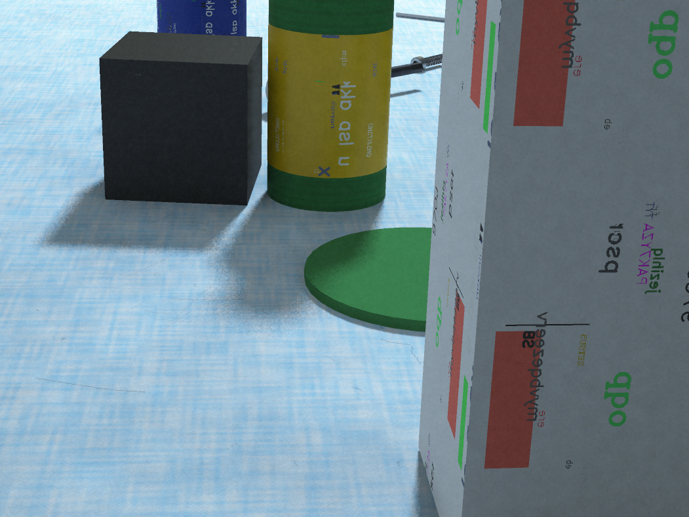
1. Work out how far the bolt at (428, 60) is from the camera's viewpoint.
78 centimetres
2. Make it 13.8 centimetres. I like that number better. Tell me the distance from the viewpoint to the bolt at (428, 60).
78 centimetres
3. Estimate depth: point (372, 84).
49.6 centimetres
